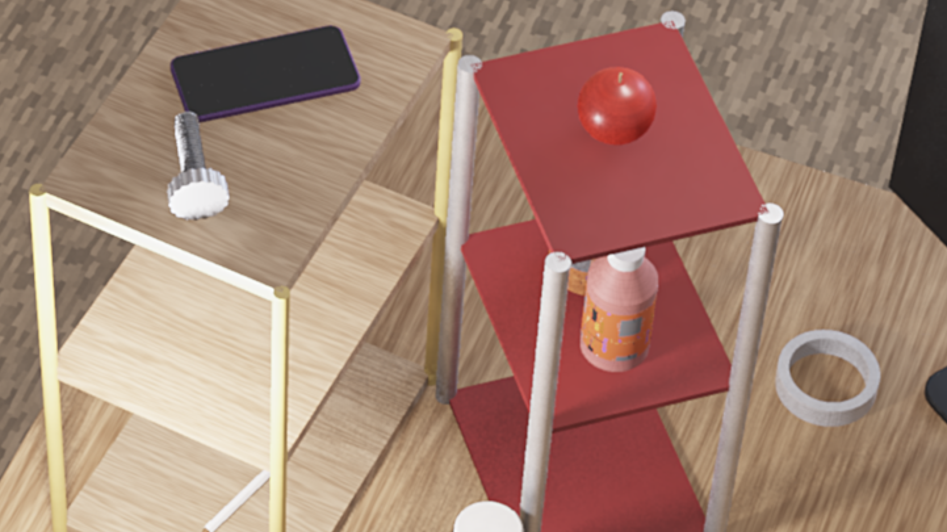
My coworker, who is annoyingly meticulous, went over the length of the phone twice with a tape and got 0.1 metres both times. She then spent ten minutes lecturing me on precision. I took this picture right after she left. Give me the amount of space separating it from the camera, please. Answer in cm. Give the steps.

Actual span = 10.0 cm (as stated)
Edge pixels: (177, 91), (351, 56)
Span in the image = √((351 - 177)² + (91 - 56)²) = 177 px
Focal length ≈ 3530 px
Distance from the camera = focal length × actual span / span in the image = 3530 × 10.0 / 177 = 199.4 cm
